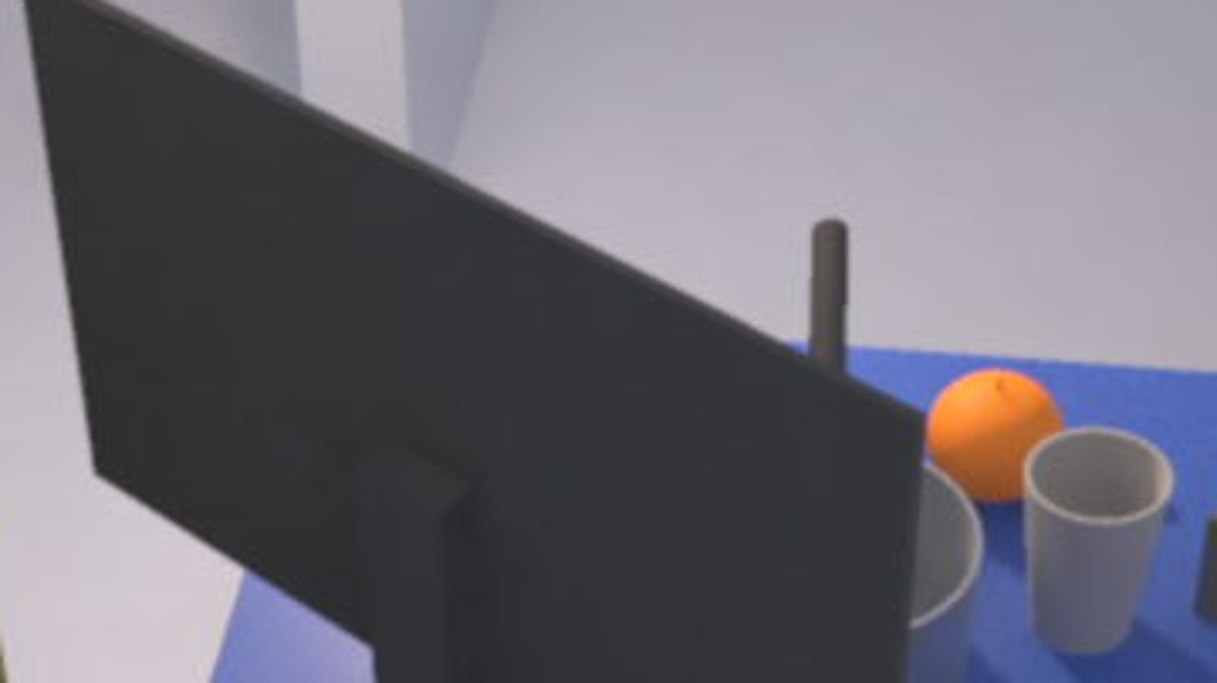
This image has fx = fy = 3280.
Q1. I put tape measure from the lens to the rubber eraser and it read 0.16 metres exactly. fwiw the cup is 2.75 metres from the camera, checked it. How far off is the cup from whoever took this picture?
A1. 2.75 metres.

